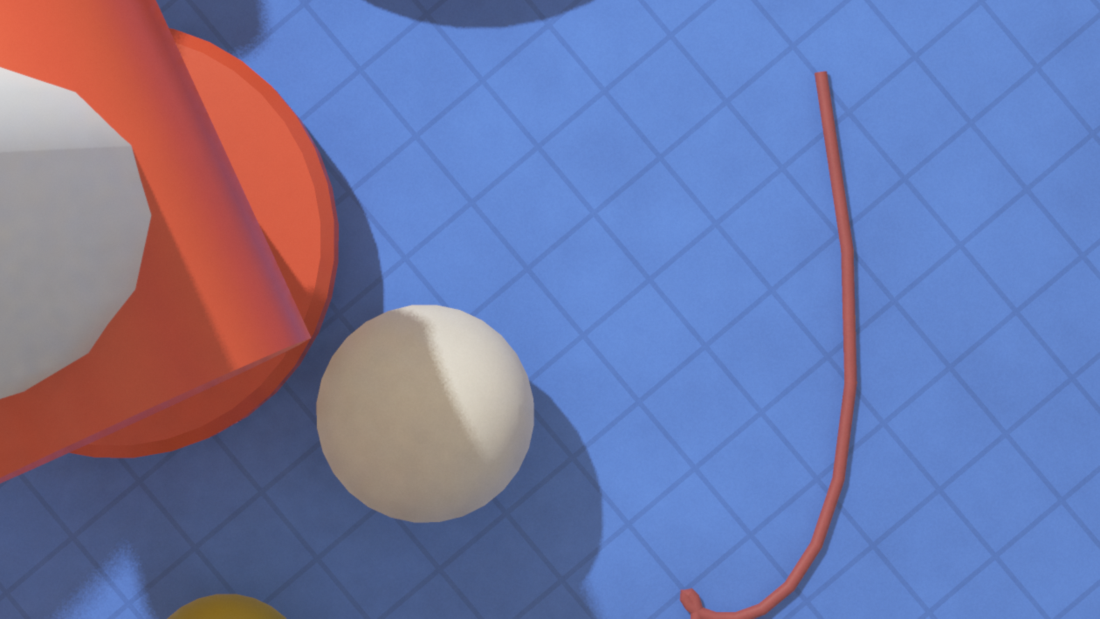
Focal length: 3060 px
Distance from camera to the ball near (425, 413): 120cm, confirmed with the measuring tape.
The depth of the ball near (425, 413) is 120cm.
